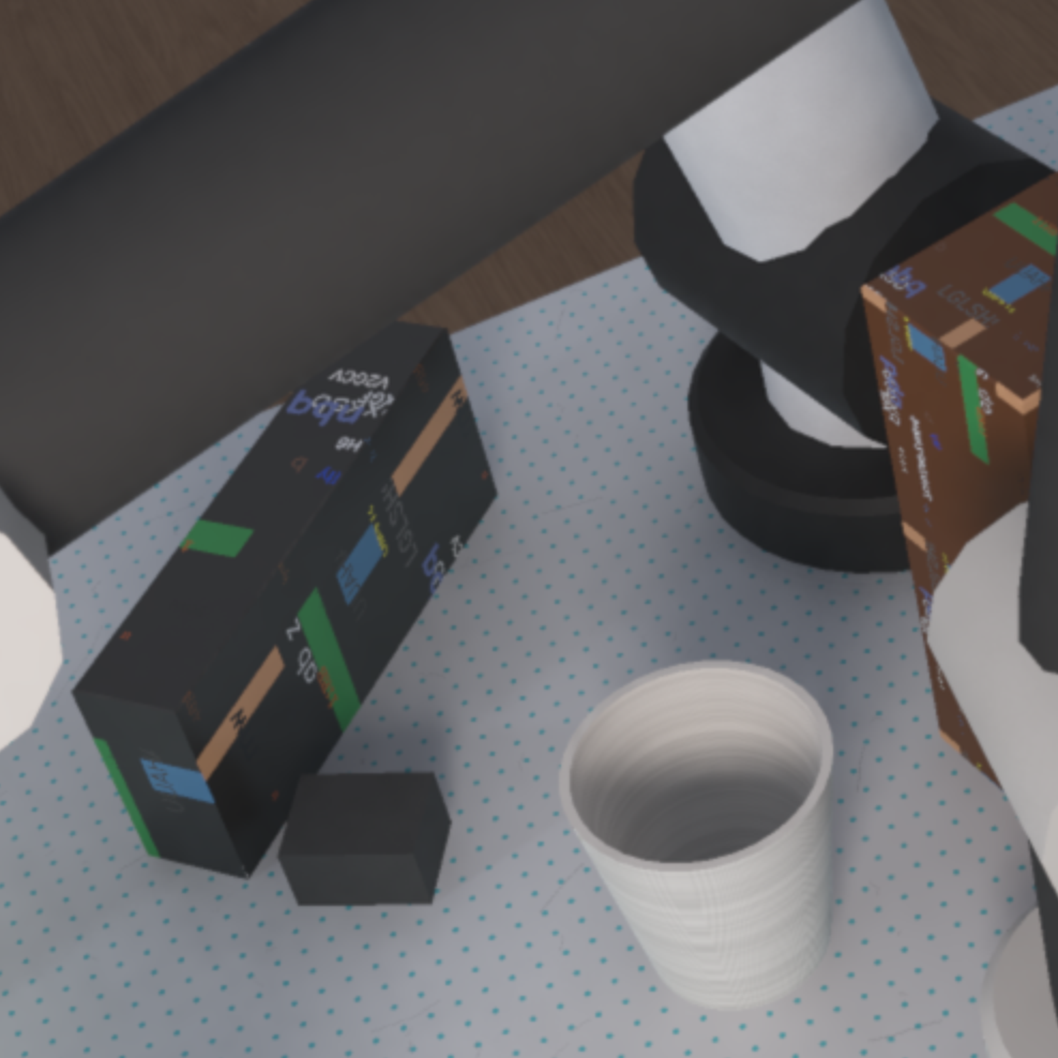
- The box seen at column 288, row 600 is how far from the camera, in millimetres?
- 907 mm
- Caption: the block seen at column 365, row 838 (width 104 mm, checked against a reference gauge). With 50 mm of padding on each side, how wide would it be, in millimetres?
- 204 mm
